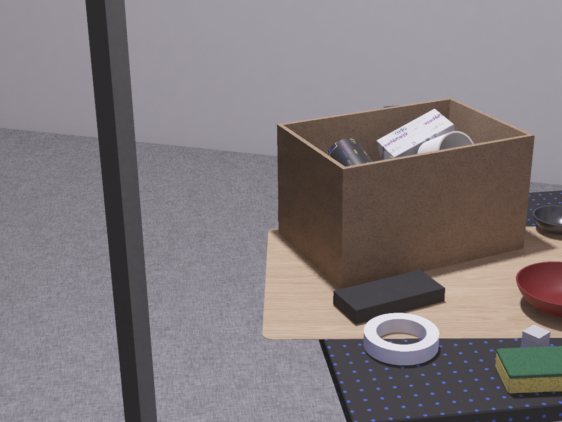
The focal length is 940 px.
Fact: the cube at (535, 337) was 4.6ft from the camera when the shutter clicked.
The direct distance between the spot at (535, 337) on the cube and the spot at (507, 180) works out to 1.2ft.
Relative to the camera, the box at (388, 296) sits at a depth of 5ft.
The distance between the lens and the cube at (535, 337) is 4.6ft.
